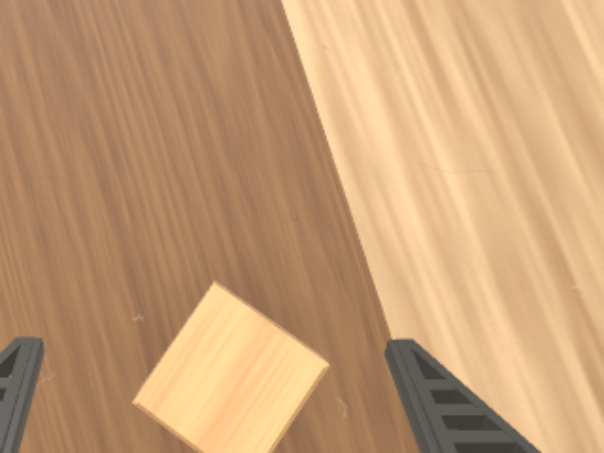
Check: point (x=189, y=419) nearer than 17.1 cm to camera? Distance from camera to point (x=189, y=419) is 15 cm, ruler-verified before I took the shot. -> yes
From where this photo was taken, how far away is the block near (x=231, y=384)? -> 15.2 cm
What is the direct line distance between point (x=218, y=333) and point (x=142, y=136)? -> 6.5 cm
